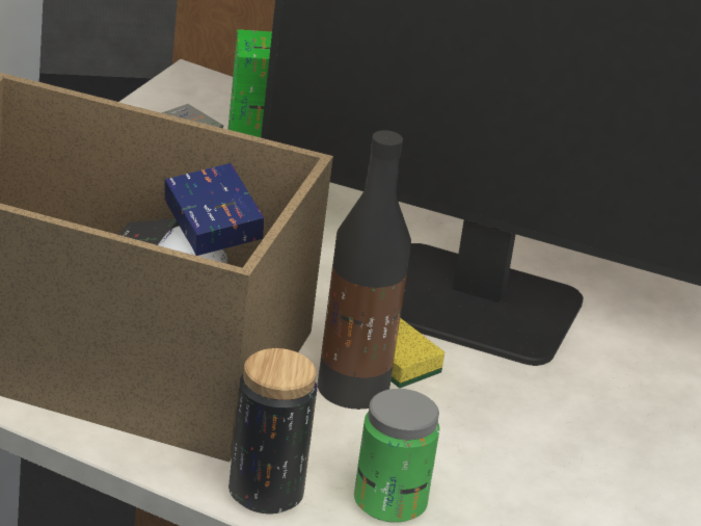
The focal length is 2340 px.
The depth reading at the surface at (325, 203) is 2.45 m.
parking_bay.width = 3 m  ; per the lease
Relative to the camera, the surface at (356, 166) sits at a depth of 2.59 m.
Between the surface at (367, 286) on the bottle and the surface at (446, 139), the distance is 0.25 m.
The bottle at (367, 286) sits 2.35 m from the camera.
